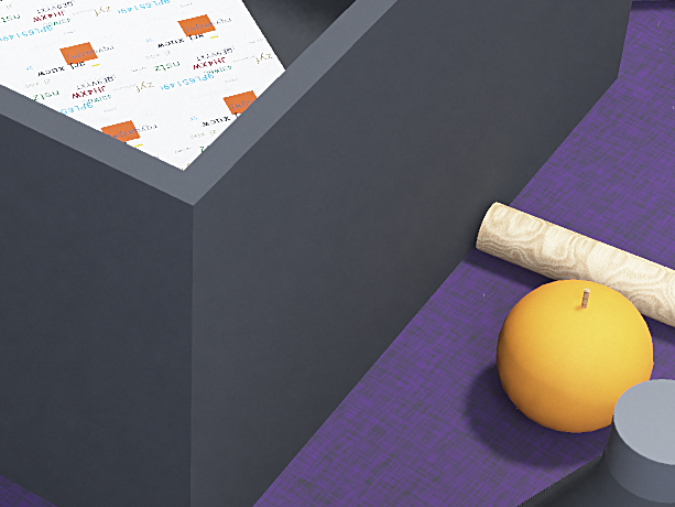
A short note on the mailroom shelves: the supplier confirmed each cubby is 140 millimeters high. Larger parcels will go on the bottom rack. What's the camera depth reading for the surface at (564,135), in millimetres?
Roughly 1130 millimeters from the viewpoint.
